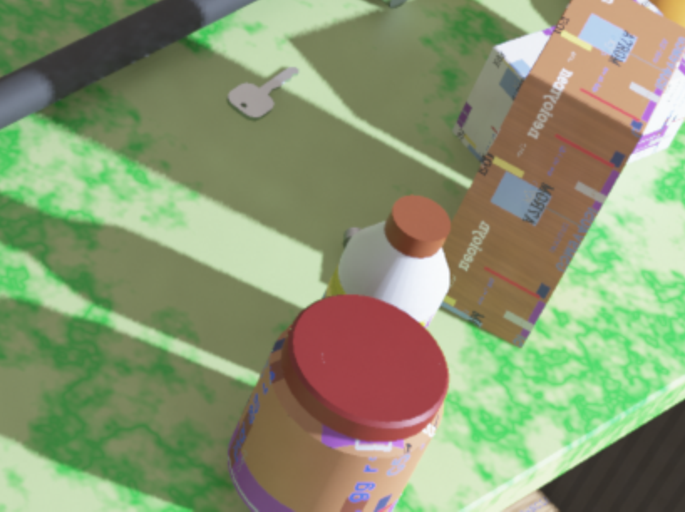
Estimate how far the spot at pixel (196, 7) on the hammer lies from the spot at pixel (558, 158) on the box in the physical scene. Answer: 0.26 m
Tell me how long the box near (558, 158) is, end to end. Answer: 0.19 m
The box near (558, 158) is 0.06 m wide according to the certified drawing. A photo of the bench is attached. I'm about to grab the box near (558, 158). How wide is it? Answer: 0.06 m
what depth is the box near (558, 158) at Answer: 1.19 m
